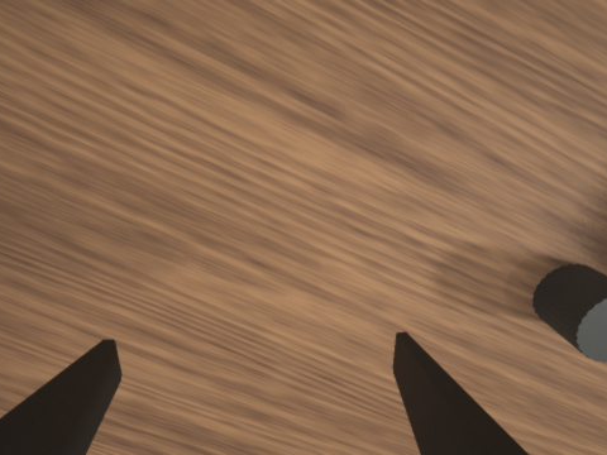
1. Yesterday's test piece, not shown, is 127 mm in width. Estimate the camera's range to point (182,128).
Roughly 135 mm from the viewpoint.
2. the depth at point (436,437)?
Looks like 86 mm.
